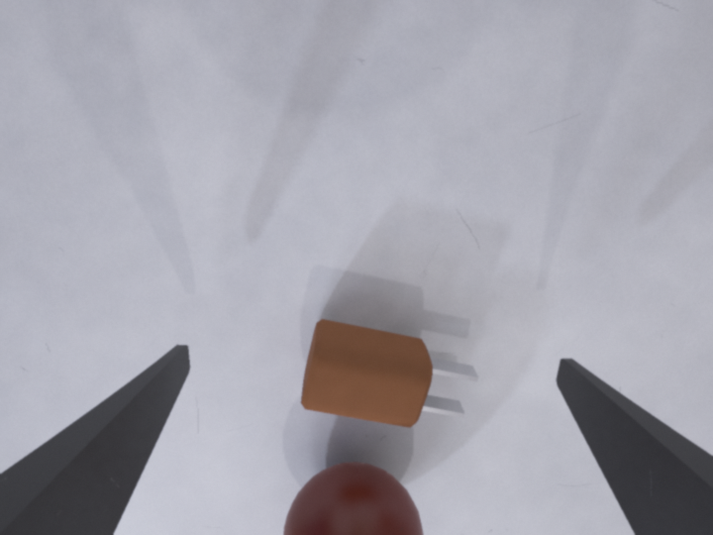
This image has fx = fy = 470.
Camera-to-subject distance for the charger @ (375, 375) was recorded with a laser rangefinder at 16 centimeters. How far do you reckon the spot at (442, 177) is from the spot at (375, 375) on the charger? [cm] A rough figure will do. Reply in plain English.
A string stretched from the spot at (375, 375) on the charger to the spot at (442, 177) would measure 7 centimeters.
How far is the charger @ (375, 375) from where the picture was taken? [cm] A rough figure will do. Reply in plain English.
The charger @ (375, 375) is at a depth of 16 centimeters.
